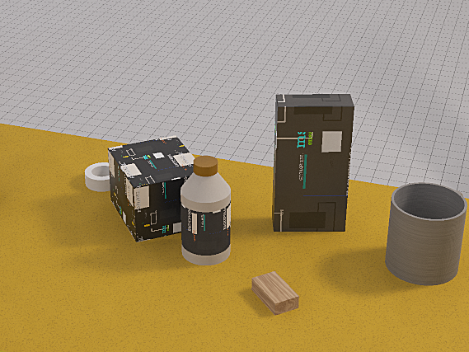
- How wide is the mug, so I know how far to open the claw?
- Approximately 3.4 inches.
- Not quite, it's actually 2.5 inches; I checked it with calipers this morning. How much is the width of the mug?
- 2.5 inches
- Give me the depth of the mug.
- Depth: 32.3 inches.
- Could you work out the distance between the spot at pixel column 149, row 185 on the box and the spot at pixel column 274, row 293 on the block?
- It comes to 6.3 inches.
